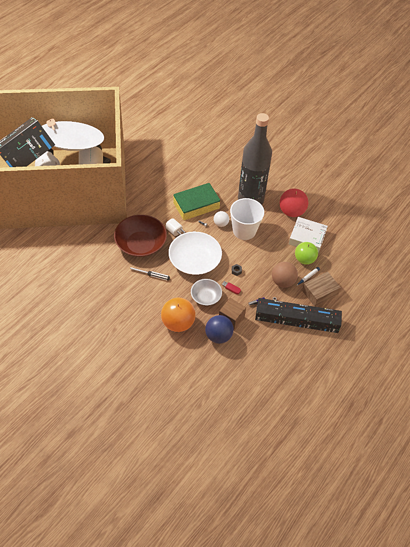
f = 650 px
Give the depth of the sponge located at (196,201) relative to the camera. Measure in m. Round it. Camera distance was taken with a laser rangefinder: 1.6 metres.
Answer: According to the information above, 1.6 metres.
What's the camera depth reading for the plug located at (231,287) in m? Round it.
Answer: It's 1.5 metres away.
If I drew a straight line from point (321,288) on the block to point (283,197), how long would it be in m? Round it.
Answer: 0.3 metres
